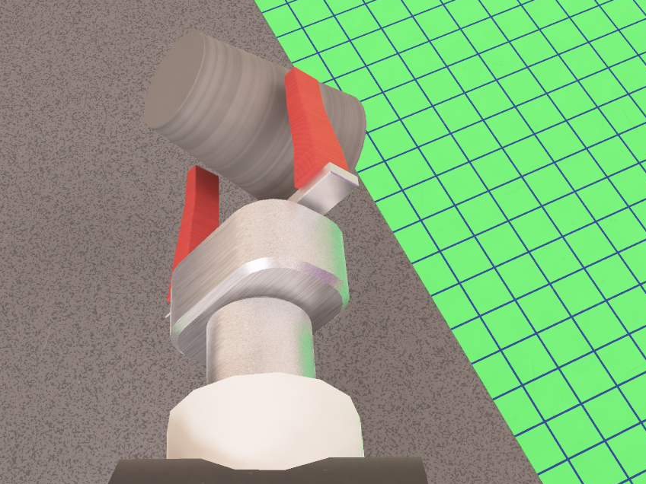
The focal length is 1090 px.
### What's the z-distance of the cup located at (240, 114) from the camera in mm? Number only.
503

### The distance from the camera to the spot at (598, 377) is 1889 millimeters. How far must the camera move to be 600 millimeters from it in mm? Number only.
1289

